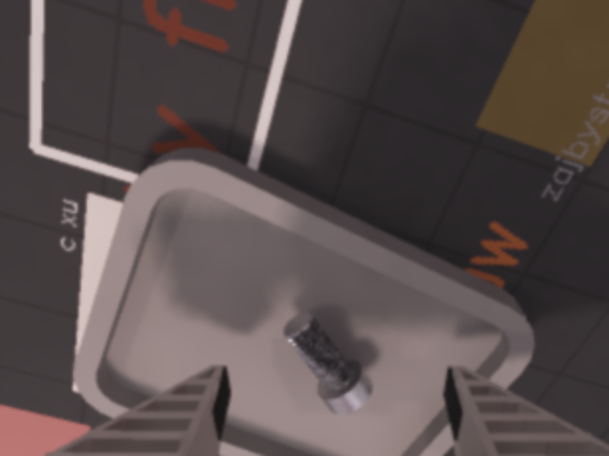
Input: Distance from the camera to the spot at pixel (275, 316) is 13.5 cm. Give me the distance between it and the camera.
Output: It's 13.5 cm away.
